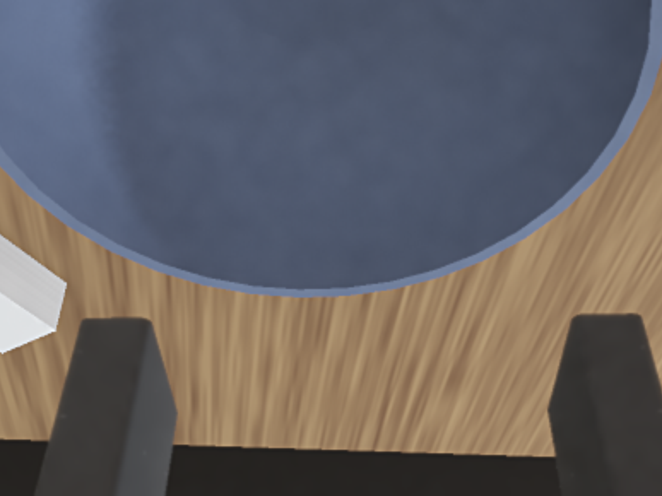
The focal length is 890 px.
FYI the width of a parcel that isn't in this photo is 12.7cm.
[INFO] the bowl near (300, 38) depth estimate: 20.8cm
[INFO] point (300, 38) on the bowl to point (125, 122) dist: 4.4cm
